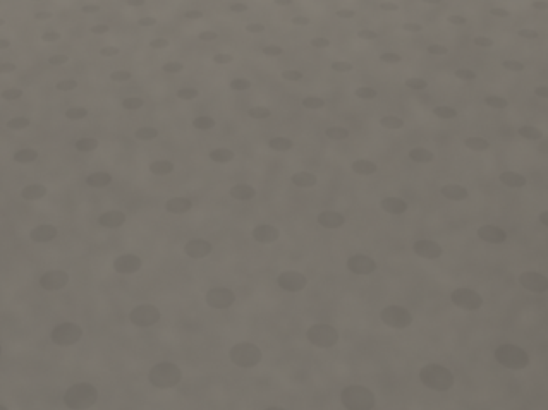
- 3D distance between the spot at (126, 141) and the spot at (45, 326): 7cm.
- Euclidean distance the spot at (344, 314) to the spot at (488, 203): 6cm.
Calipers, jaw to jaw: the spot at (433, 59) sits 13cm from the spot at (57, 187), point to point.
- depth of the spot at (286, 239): 21cm.
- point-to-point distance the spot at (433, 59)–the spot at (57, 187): 13cm.
